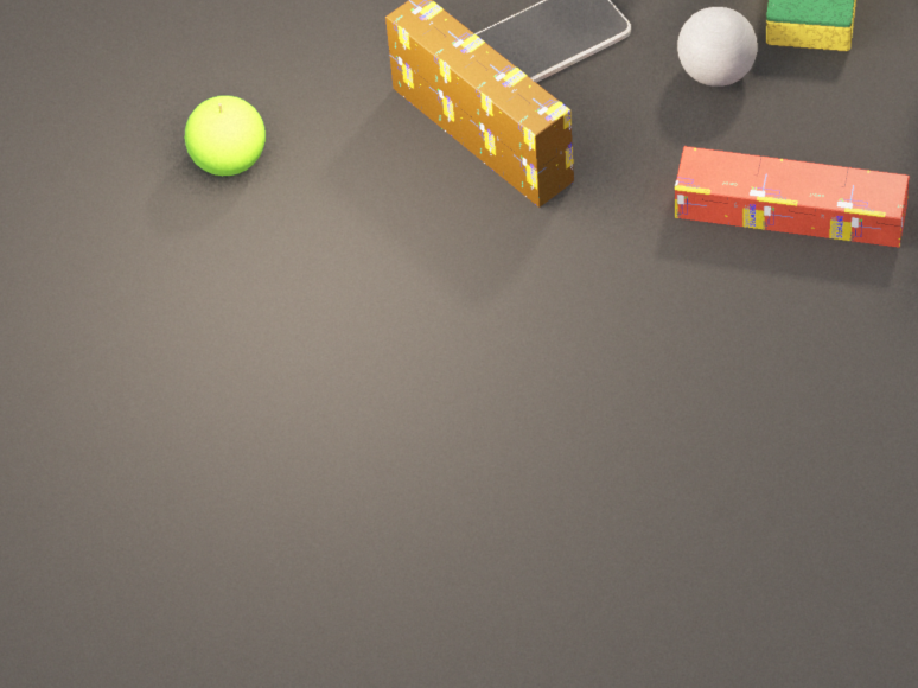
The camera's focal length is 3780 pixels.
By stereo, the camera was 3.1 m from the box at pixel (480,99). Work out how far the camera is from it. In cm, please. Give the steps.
Depth = 310.0 cm (your figure)
There's nothing to calculate: the depth is 310.0 cm.
